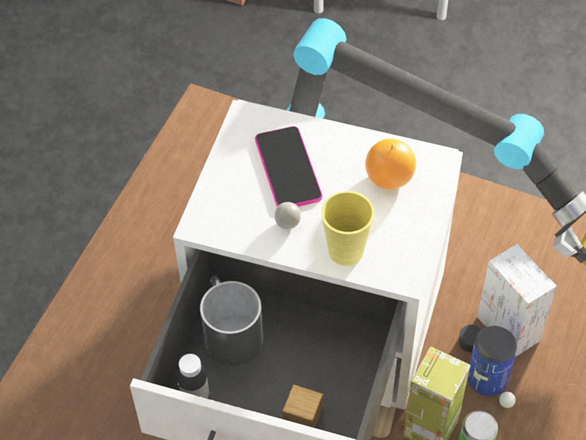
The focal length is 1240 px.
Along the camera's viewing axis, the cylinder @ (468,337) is 2.07 meters out.
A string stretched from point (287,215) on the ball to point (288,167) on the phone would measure 0.11 meters.
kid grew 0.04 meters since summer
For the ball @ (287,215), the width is 0.04 meters.
